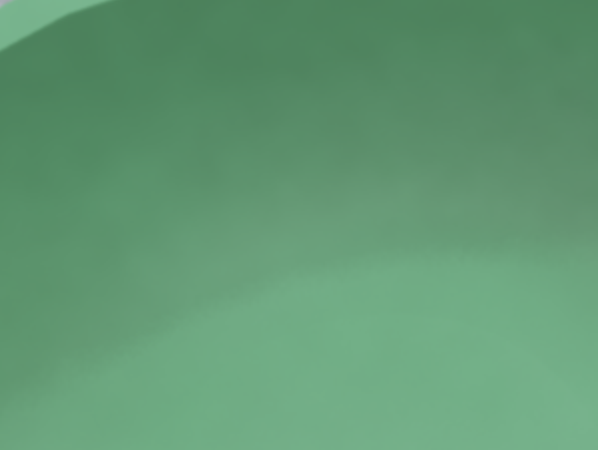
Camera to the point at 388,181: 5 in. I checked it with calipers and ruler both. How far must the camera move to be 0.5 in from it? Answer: That would be 4.5 in.
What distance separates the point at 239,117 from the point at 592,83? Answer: It comes to 1.5 in.
